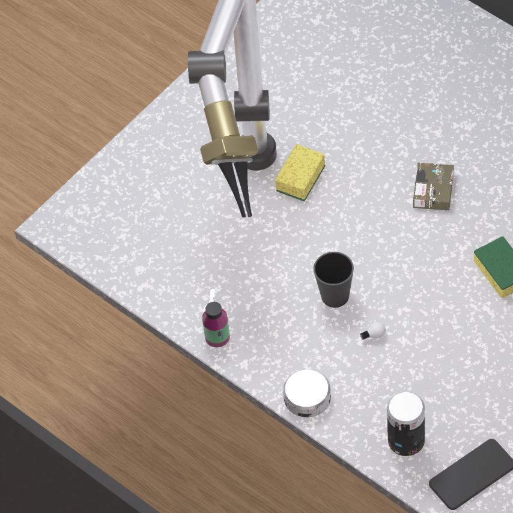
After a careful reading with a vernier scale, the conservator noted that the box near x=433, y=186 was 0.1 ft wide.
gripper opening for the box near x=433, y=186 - 0.1 ft
